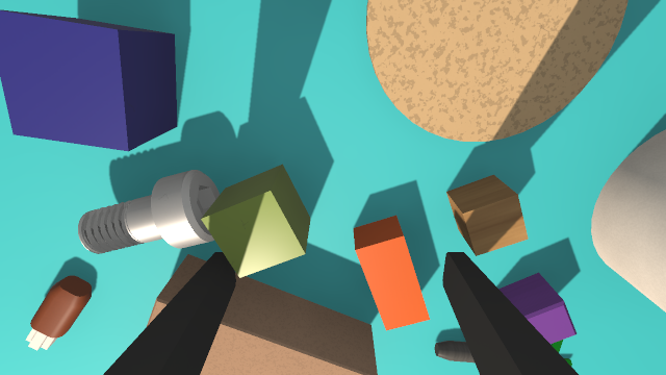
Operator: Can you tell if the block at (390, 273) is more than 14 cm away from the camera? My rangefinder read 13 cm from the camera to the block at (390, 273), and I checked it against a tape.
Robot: no
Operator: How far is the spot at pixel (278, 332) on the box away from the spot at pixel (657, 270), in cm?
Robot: Straight line: 13 cm.
